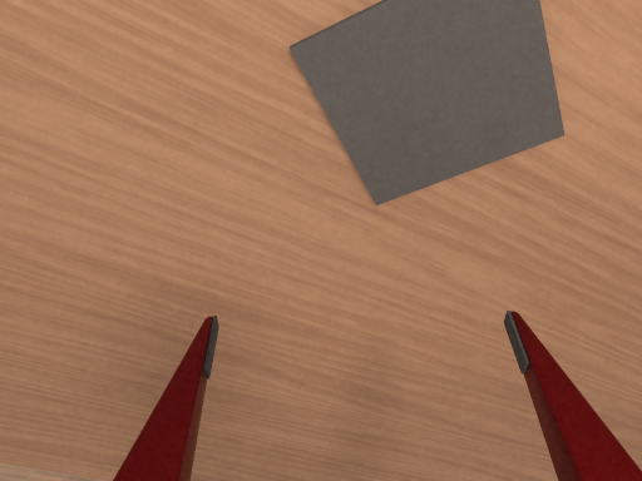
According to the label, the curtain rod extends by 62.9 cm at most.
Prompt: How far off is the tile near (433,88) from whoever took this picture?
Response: ~21.3 cm

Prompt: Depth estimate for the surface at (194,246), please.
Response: ~27.6 cm

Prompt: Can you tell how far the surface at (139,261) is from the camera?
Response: ~28.3 cm

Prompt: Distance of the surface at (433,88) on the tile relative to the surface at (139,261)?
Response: ~17.4 cm

